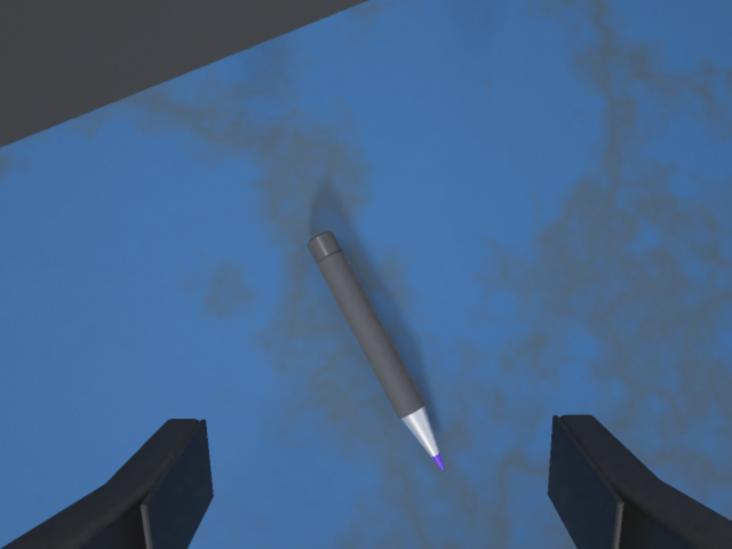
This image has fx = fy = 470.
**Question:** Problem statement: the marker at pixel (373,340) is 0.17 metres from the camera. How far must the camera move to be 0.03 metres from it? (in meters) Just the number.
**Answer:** 0.14

